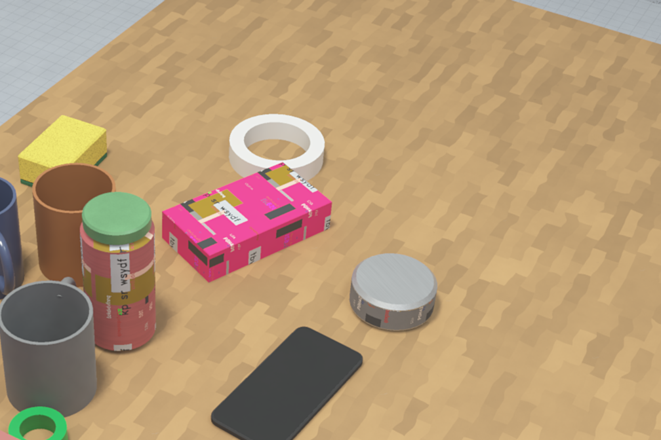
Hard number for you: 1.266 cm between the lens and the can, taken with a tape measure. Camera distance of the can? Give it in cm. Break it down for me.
1.266 cm can't be right, so I'll go by the picture.
True size ≈ 8.2 cm
Endpoints: (351, 286), (434, 298)
Apparent size = √((434 − 351)² + (298 − 286)²) = 84 px
Focal length ≈ 1290 px
Depth = focal length × true size / apparent size = 1290 × 8.2 / 84 = 125.9 cm
